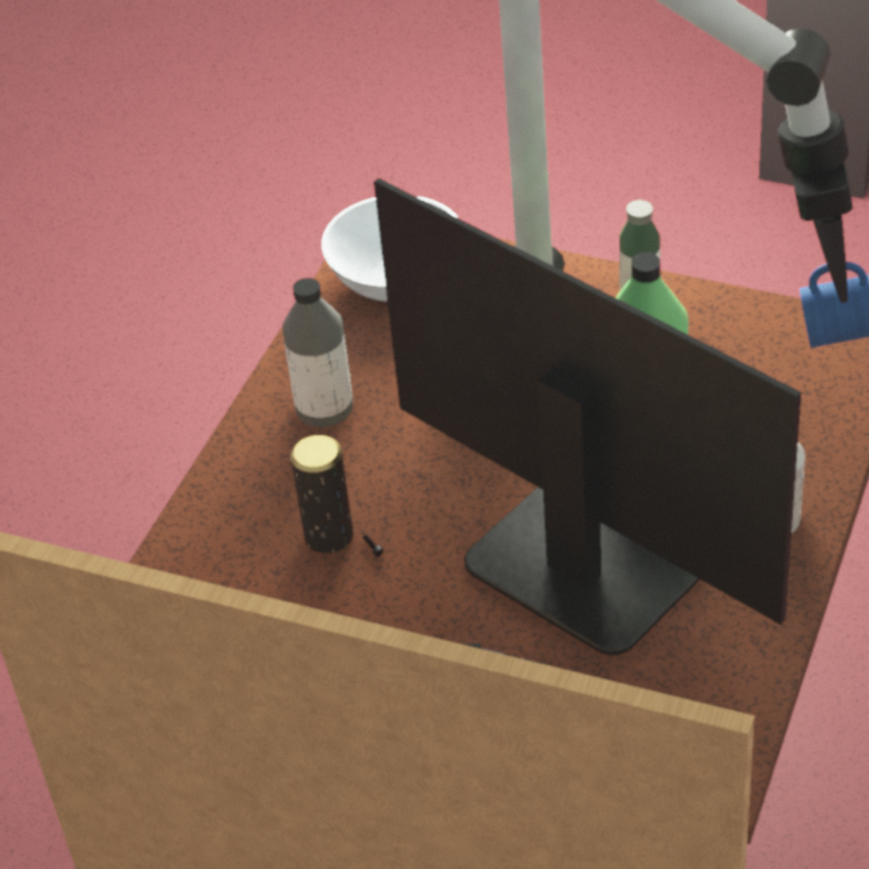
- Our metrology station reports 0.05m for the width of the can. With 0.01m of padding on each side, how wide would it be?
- Going by the figure you gave, it's 0.07m.
